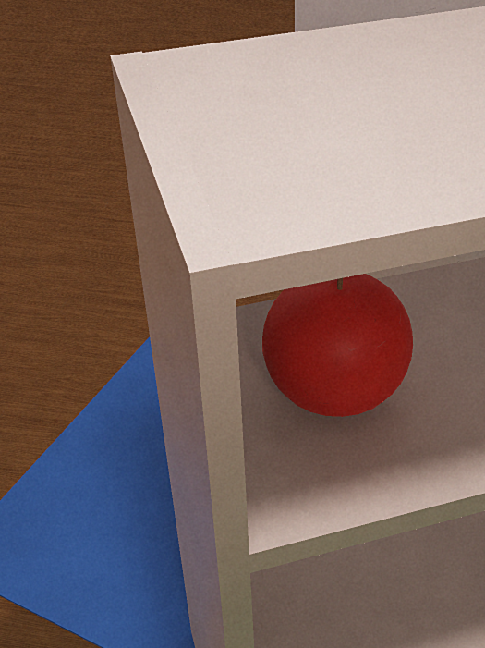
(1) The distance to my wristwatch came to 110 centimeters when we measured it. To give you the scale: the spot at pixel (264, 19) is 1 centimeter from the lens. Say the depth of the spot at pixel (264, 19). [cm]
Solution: It looks closer to 321.9 centimeters, so I'd double-check that 1 centimeter.
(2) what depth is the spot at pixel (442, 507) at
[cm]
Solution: 41.8 centimeters
